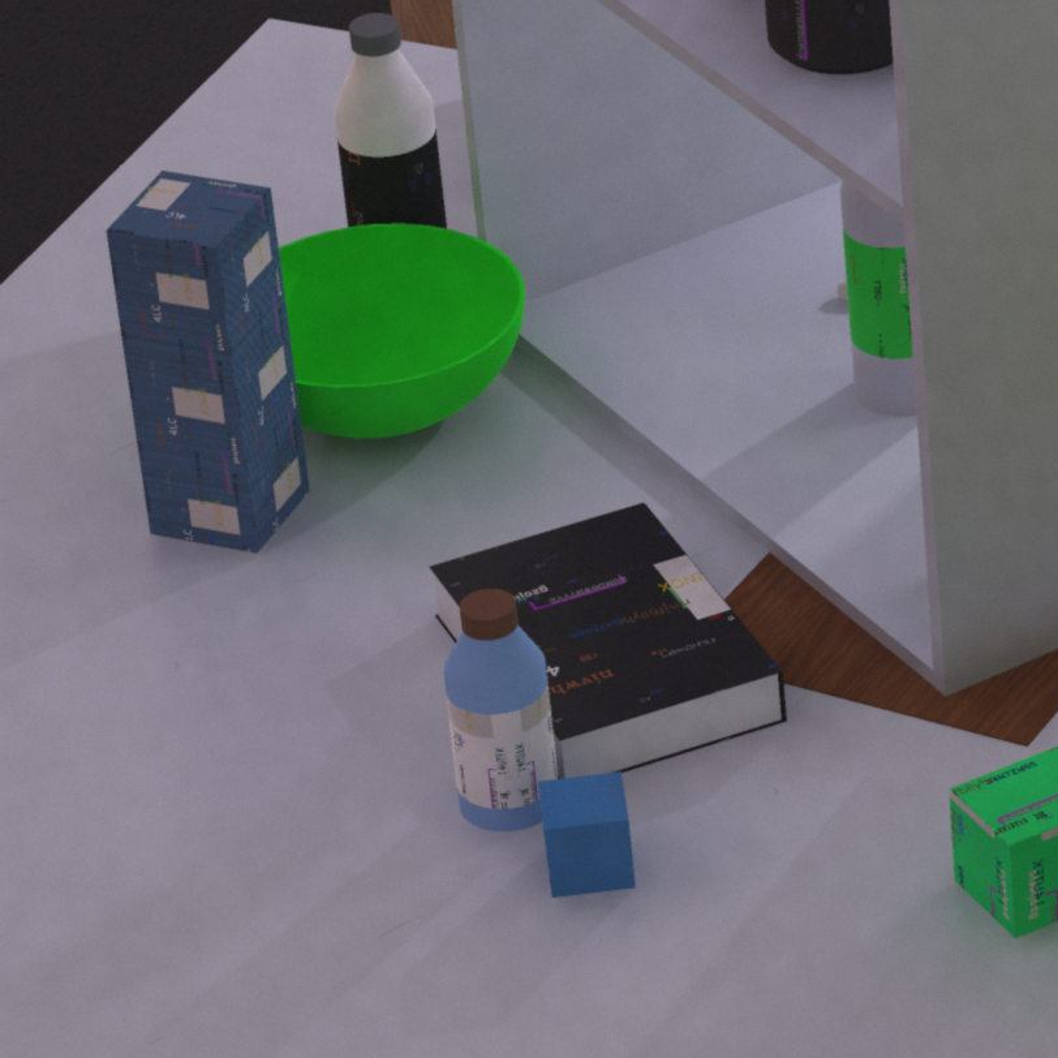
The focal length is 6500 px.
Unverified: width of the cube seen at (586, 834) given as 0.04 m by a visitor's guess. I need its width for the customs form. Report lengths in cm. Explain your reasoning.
Depth ≈ 342.7 cm
Endpoints: (545, 839), (628, 829)
Apparent size = √((628 - 545)² + (839 - 829)²) = 84 px
True size = depth × apparent size / focal length = 342.7 × 84 / 6500 = 4.4 cm
